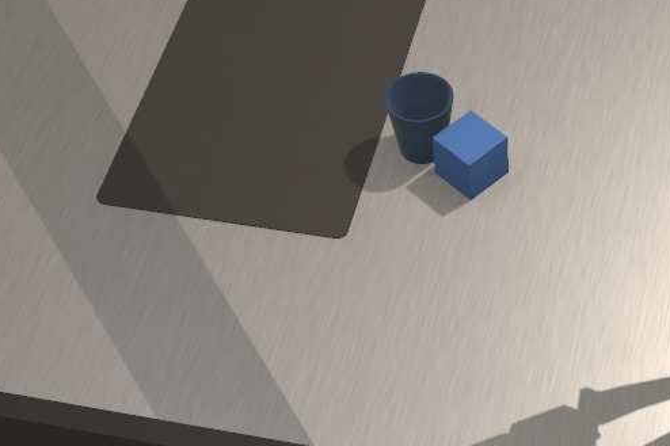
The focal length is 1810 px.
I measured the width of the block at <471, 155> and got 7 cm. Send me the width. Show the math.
Real size = 7.0 cm, as given
Answer: 7.0 cm
